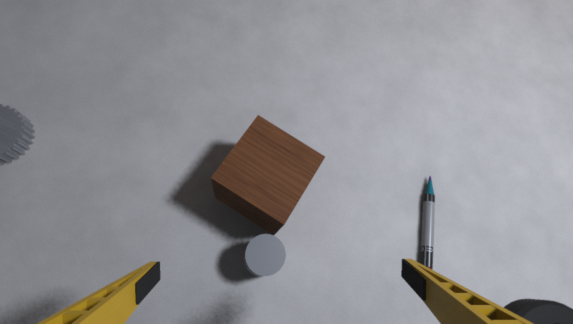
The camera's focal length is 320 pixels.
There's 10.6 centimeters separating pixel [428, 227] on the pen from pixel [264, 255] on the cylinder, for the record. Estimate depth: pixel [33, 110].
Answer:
approximately 18.9 centimeters
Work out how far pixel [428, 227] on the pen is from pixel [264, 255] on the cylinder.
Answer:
10.6 centimeters
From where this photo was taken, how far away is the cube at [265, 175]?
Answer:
approximately 15.5 centimeters
